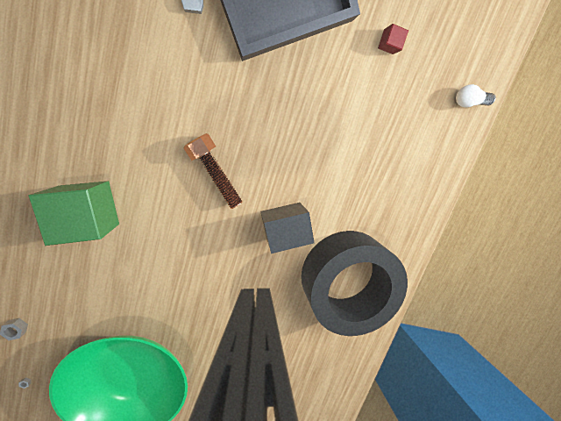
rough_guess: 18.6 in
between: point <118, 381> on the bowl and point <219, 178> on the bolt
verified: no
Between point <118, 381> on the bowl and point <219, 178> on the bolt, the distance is 11.4 in.
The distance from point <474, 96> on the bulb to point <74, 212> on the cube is 16.3 in.
